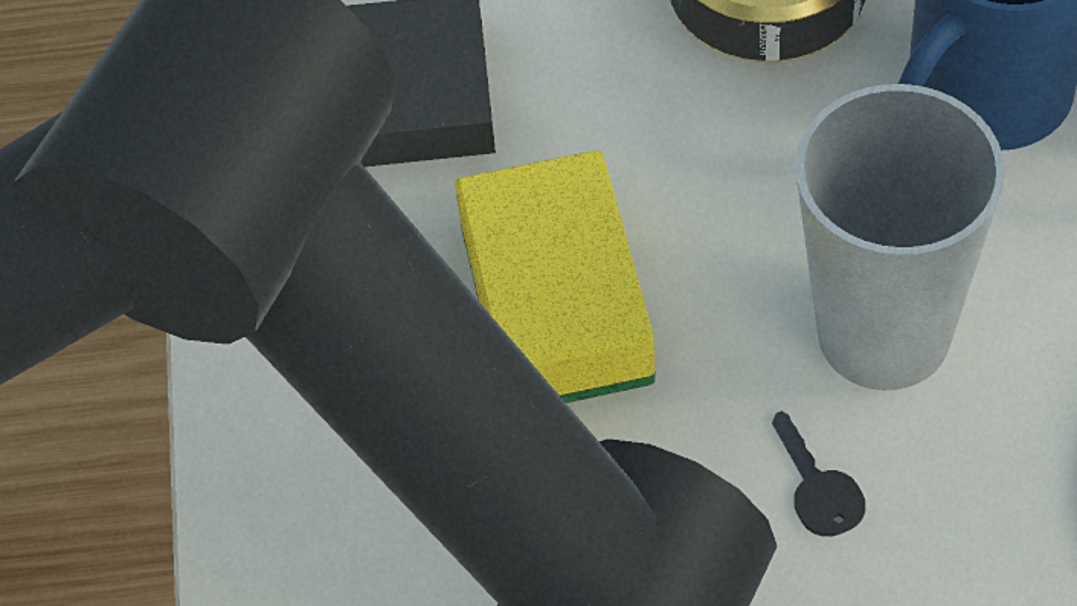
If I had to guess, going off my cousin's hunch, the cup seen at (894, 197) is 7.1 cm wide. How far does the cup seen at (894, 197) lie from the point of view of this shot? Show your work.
True size: about 6.8 cm
Edge pixels: (801, 205), (976, 264)
Apparent size = sqrt((976 - 801)^2 + (264 - 205)^2) = 185 px
Focal length: about 2700 px
Distance = focal length * true size / apparent size = 2700 * 6.8 / 185 = 99.2 cm
